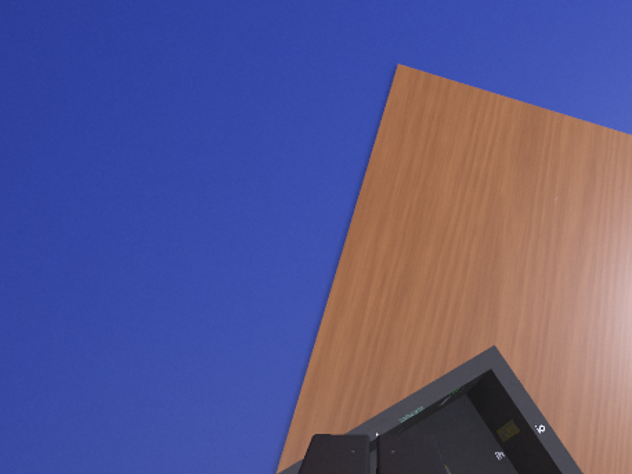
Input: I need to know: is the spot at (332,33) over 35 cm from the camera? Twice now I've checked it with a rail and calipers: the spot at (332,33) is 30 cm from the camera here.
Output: nope
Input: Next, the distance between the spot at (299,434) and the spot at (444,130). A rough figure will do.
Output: 12 cm
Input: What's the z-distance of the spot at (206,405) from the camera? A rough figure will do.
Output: 23 cm
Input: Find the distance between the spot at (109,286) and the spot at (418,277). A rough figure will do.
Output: 10 cm
